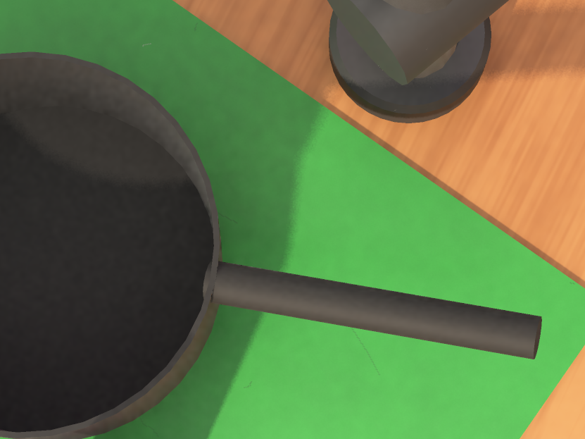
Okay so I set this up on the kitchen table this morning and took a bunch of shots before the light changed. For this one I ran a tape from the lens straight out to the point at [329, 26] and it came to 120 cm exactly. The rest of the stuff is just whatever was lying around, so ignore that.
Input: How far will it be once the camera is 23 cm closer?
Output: 97 cm.
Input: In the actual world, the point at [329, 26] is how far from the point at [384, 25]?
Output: 17.1 cm.
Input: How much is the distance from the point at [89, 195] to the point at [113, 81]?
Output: 11.2 cm.
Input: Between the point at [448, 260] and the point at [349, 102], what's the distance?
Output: 10.6 cm.
